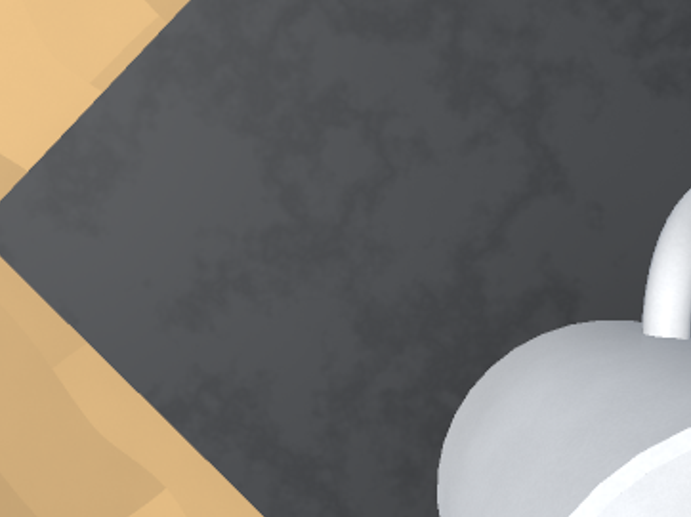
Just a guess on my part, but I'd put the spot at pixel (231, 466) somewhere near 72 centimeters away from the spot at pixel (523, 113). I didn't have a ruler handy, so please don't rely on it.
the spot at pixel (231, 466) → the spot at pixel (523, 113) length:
12 centimeters
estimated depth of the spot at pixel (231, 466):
21 centimeters
